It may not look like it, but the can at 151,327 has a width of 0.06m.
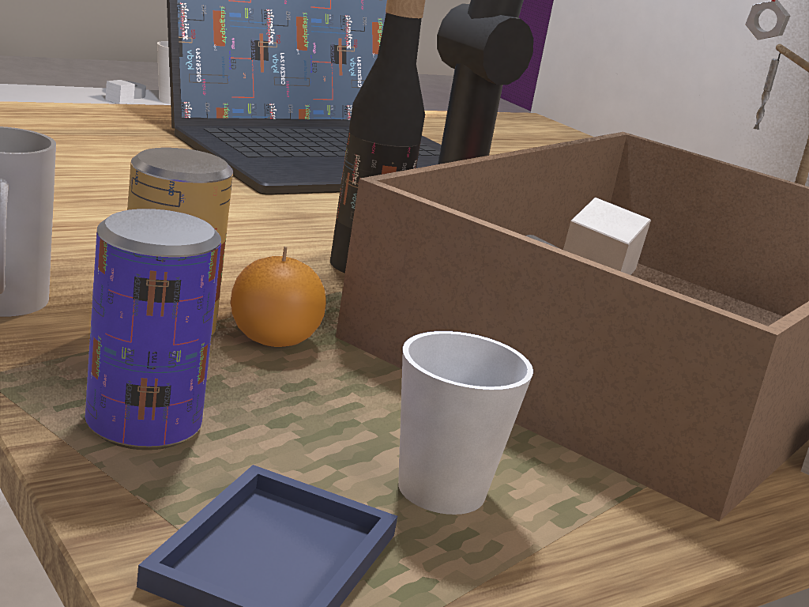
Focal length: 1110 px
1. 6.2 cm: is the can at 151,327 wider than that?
nope
